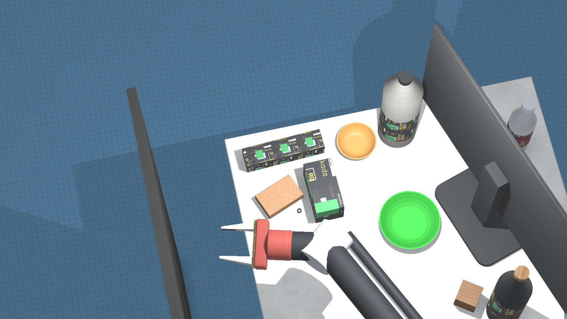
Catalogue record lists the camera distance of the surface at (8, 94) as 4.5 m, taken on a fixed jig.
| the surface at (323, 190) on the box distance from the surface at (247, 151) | 0.2 m. |
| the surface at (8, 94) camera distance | 4.5 m. |
